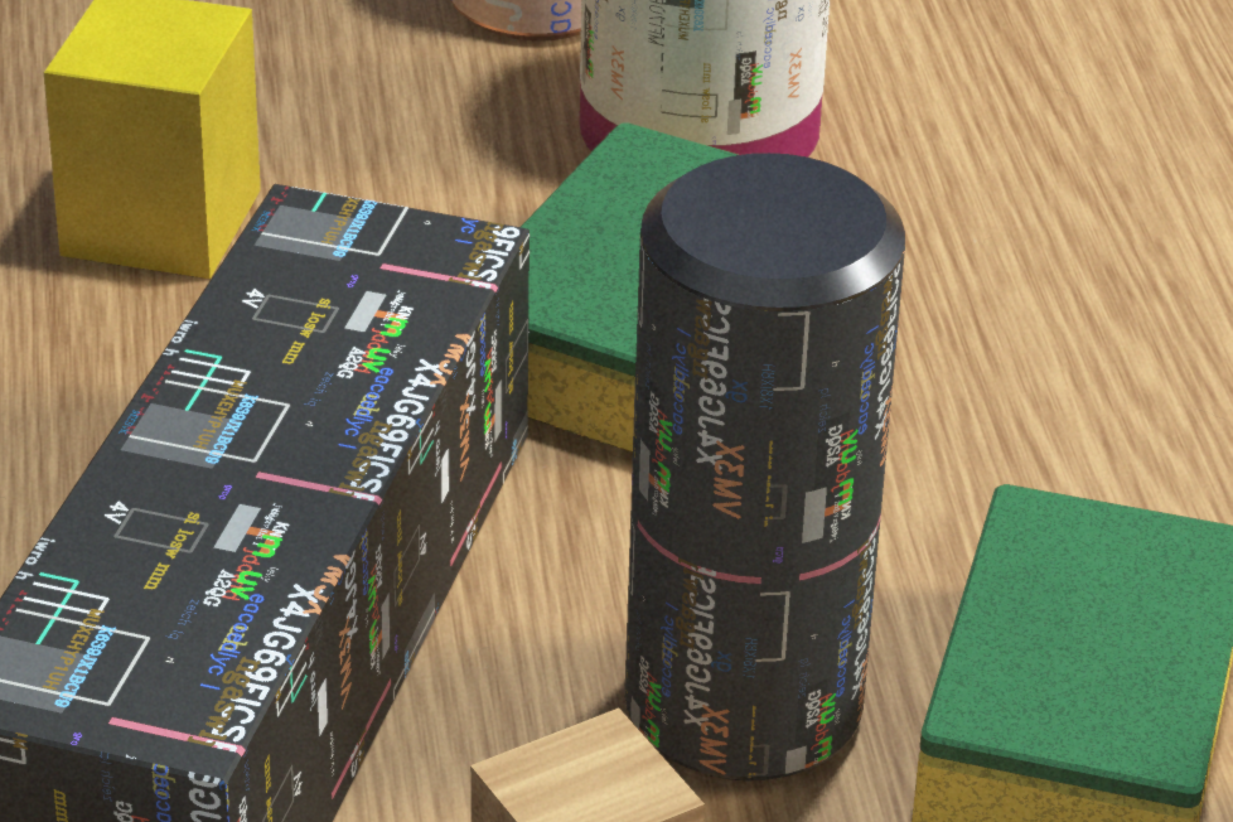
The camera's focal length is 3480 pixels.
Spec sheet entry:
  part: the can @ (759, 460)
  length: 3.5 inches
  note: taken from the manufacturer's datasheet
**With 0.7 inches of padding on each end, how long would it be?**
4.9 inches

